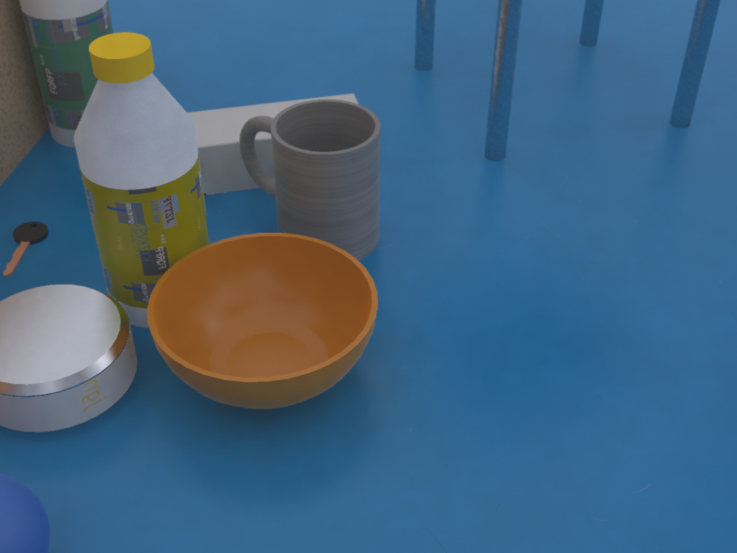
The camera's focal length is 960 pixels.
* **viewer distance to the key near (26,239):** 613 millimeters.
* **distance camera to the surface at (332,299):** 542 millimeters.
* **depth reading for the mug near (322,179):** 557 millimeters.
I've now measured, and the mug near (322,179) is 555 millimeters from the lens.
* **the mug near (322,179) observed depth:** 555 millimeters.
